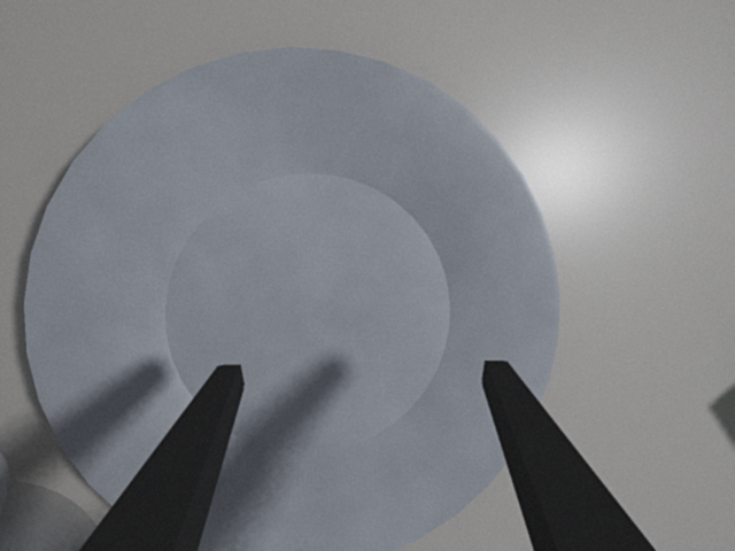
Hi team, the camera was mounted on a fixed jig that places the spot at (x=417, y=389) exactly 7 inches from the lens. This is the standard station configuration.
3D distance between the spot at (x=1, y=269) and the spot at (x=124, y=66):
3 inches.
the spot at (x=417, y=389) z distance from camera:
7 inches.
